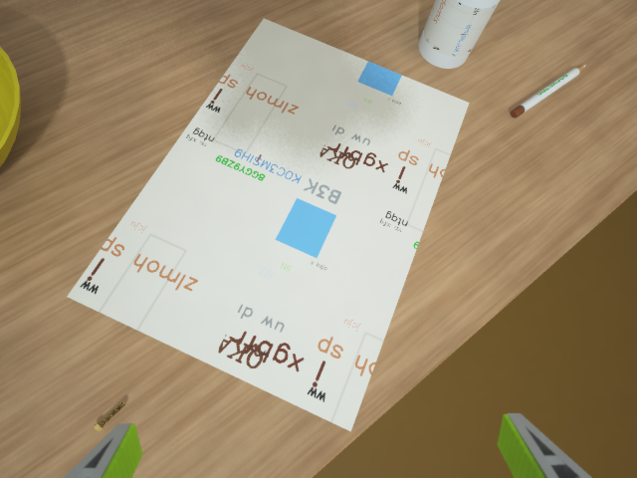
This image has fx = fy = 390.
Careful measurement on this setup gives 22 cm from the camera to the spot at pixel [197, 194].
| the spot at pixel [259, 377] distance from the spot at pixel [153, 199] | 11 cm |
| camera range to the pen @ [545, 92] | 27 cm |
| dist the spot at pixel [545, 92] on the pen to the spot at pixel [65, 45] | 32 cm |
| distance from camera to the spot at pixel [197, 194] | 22 cm |
